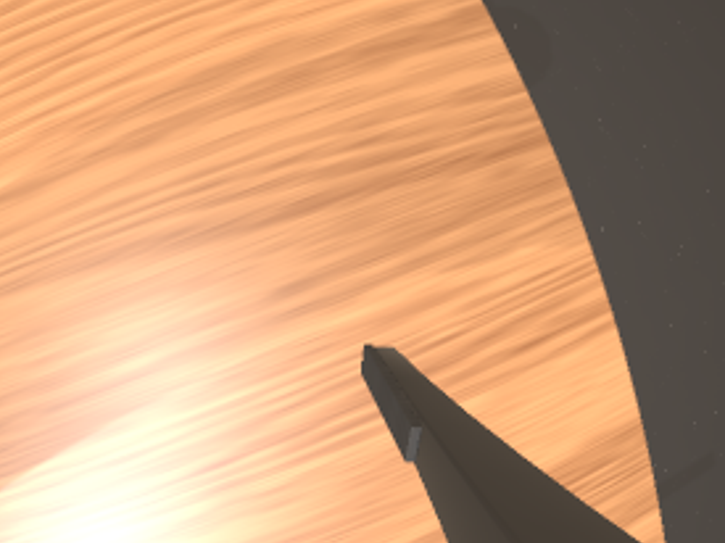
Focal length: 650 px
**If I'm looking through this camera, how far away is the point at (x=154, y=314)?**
24 centimetres

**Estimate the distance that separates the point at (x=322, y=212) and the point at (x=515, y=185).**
8 centimetres

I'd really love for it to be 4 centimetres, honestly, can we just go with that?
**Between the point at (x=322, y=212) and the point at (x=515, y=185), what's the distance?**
8 centimetres

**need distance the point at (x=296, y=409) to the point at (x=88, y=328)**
9 centimetres

